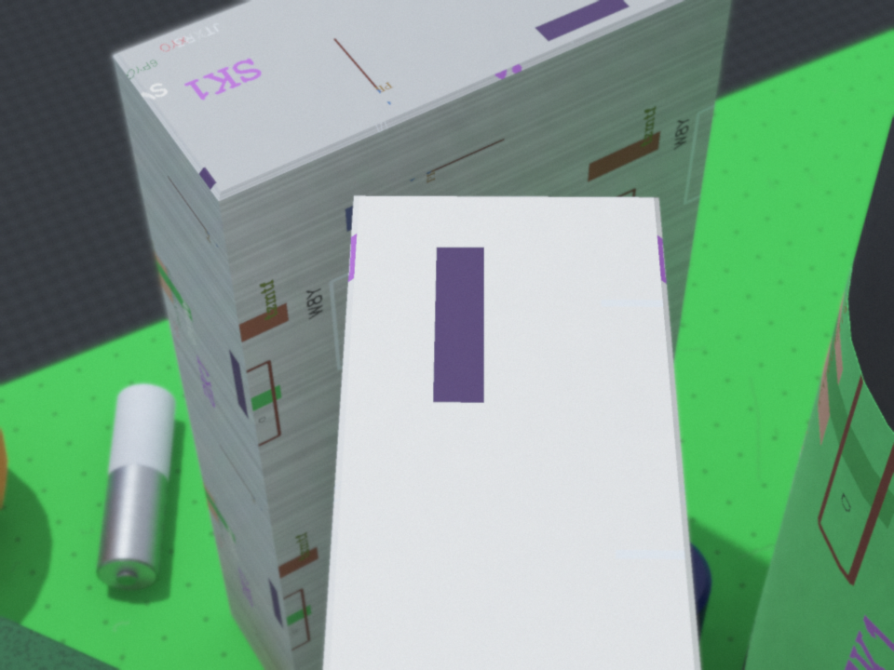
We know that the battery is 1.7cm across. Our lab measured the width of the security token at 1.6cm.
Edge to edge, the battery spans 1.7cm.
